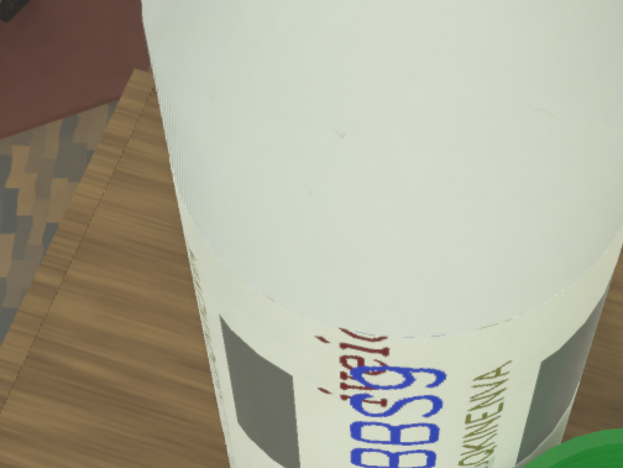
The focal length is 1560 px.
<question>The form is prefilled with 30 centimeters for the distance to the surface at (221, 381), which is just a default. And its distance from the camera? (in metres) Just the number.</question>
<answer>0.294</answer>
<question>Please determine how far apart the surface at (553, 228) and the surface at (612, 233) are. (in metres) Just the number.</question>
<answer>0.025</answer>
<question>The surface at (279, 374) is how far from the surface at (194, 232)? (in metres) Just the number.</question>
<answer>0.03</answer>
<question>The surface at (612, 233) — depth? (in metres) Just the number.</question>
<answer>0.233</answer>
